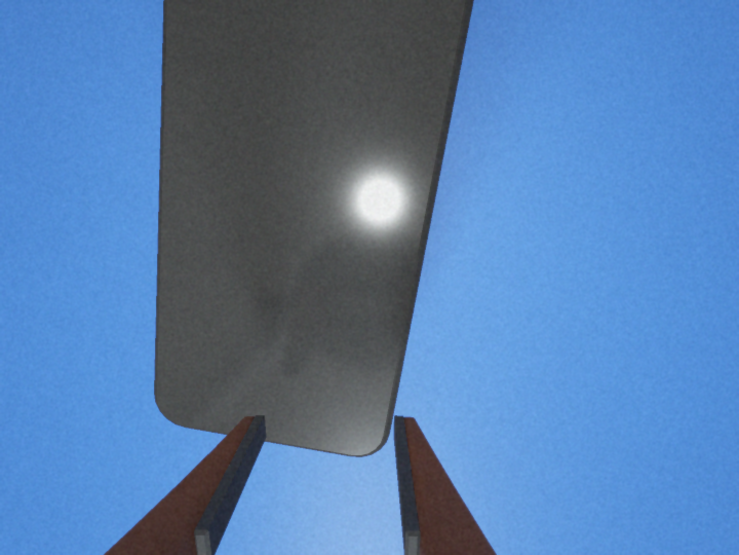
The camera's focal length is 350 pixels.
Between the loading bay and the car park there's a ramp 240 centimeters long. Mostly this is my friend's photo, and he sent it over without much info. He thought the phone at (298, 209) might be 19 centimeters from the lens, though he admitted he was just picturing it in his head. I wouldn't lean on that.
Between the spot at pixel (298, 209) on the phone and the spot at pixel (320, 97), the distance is 3 centimeters.
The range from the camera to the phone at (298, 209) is 9 centimeters.
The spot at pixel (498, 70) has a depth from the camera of 9 centimeters.
